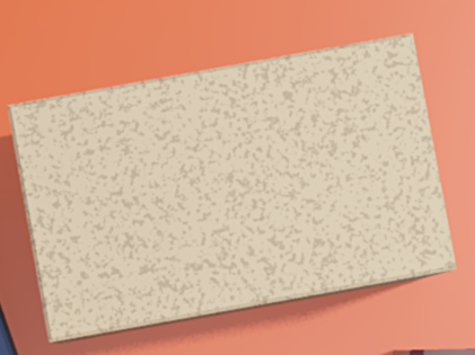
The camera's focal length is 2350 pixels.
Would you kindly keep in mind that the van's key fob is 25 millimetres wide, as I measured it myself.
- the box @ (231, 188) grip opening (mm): 51
